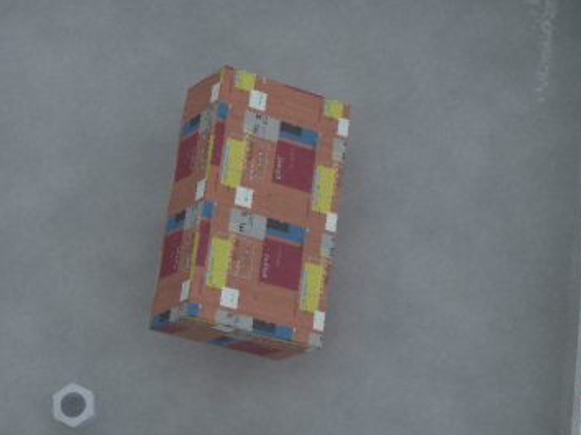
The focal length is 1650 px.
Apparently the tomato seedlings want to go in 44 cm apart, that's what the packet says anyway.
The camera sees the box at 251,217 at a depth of 104.3 cm.
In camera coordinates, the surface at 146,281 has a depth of 111.7 cm.
